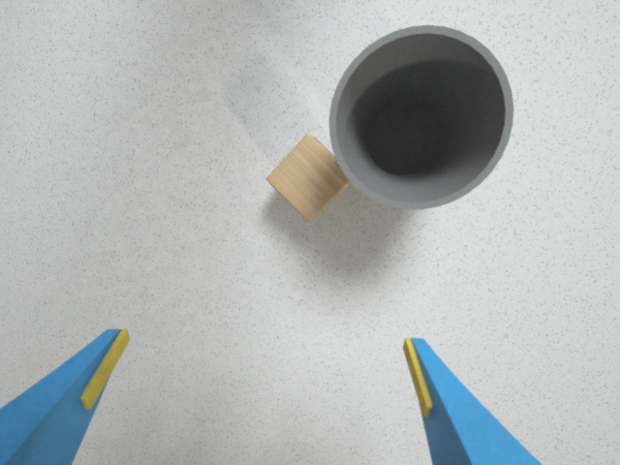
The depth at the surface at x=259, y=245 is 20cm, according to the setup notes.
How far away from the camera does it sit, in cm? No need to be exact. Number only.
20

